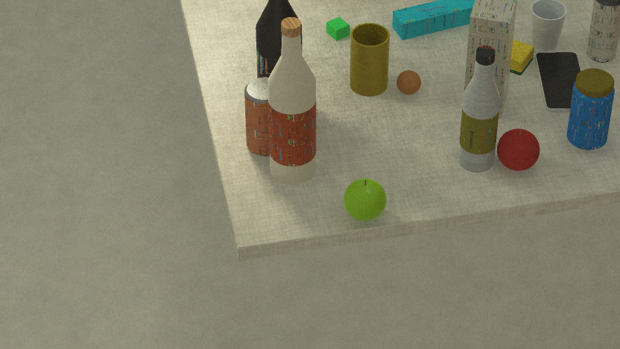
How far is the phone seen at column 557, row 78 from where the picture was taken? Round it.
267 centimetres
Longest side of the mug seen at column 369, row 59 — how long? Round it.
13 centimetres
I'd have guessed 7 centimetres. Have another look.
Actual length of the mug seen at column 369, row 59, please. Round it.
13 centimetres
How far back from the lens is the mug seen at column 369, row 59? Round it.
258 centimetres
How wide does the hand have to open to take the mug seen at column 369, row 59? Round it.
7 centimetres
